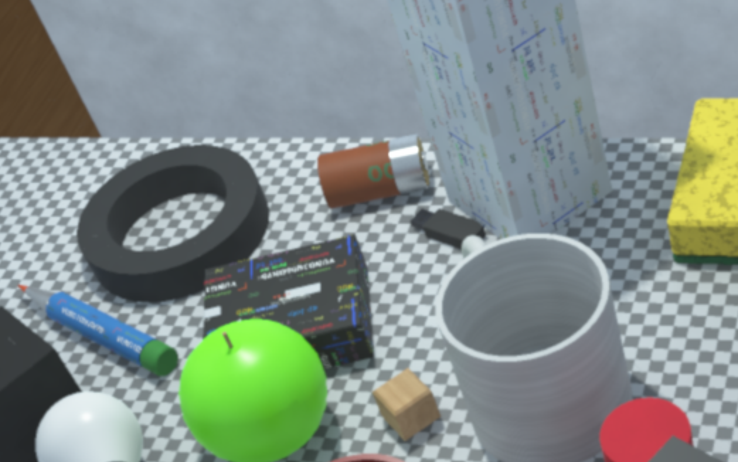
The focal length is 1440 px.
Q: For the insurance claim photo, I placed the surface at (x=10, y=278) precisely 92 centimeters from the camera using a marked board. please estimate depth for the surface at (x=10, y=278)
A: 92 centimeters
